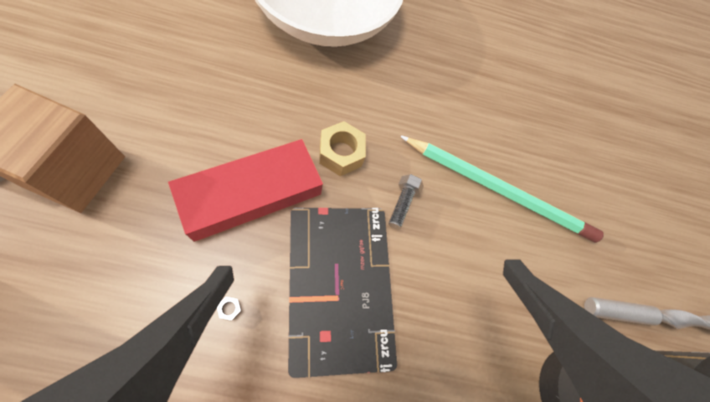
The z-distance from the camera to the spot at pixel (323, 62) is 0.24 meters.
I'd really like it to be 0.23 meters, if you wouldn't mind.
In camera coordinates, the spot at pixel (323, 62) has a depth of 0.24 meters.
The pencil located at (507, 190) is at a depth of 0.22 meters.
